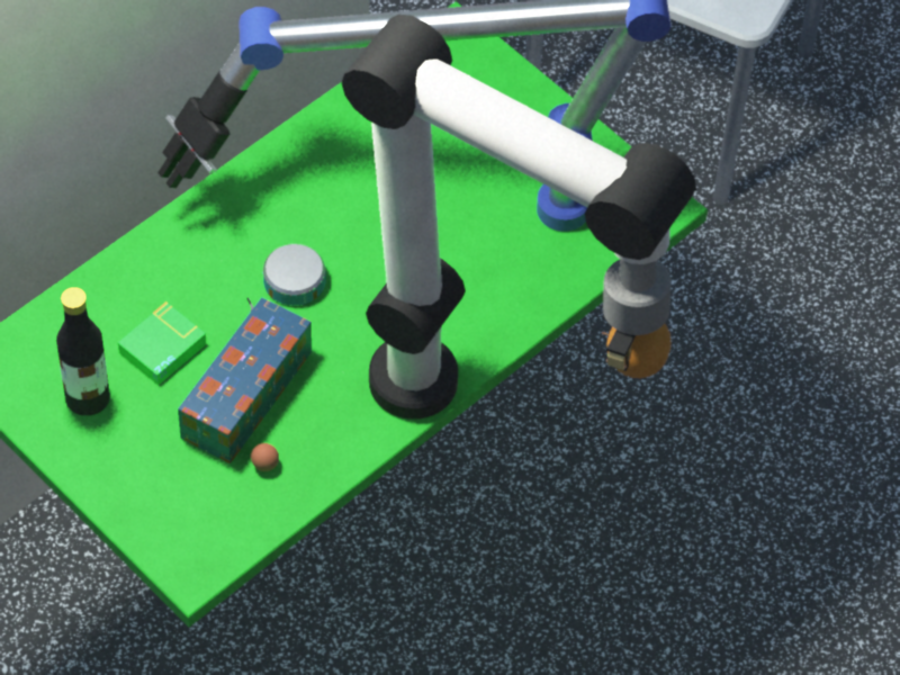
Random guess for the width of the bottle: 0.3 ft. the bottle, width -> The bottle: about 0.2 ft.
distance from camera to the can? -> Estimated at 12.7 ft.
